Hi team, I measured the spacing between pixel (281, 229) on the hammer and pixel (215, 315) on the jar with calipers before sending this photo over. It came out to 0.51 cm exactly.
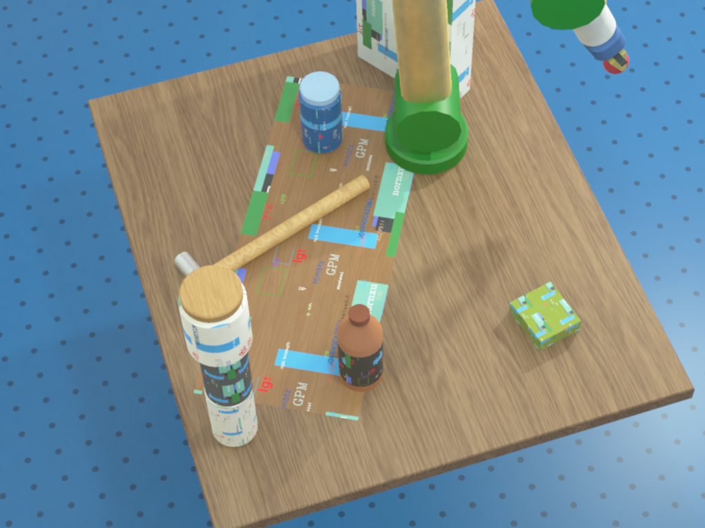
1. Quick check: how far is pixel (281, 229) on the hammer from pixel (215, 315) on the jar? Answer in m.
Roughly 0.51 m. The 0.51 cm figure must have the wrong number or unit.
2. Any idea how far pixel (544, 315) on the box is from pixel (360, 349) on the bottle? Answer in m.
0.31 m
